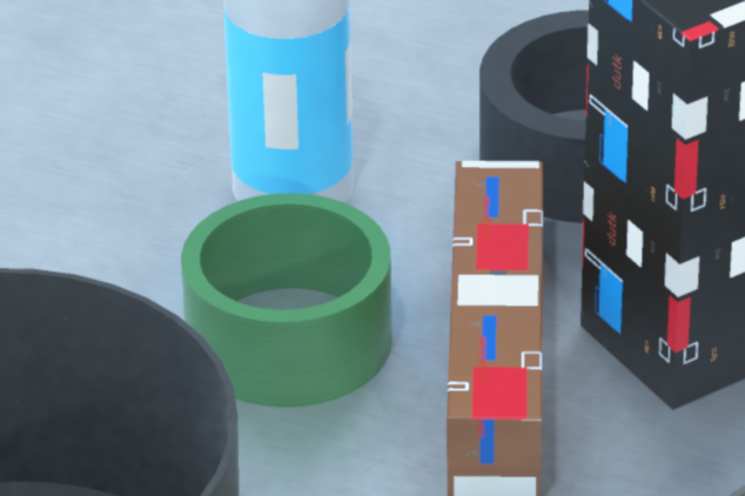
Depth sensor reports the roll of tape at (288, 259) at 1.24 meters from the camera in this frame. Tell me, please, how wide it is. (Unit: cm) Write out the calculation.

Depth = 124.0 cm (as stated)
Edge pixels: (184, 302), (391, 298)
Span in the image = √((391 − 184)² + (302 − 298)²) = 207 px
Focal length ≈ 3820 px
Physical span = depth × span in the image / focal length = 124.0 × 207 / 3820 = 6.7 cm
